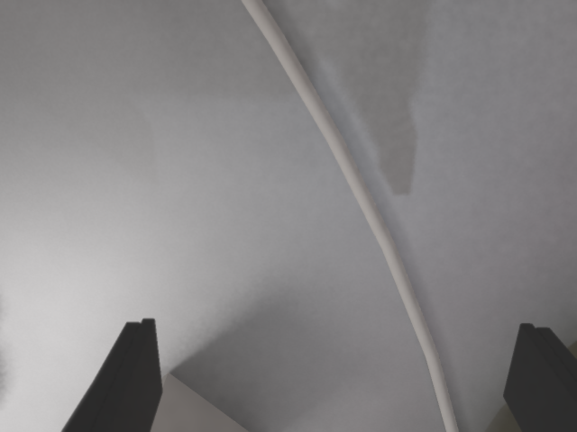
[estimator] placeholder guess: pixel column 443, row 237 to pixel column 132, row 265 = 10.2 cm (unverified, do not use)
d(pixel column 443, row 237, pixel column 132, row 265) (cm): 10.1
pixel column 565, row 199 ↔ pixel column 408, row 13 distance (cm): 7.3
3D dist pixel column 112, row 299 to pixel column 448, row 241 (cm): 11.3
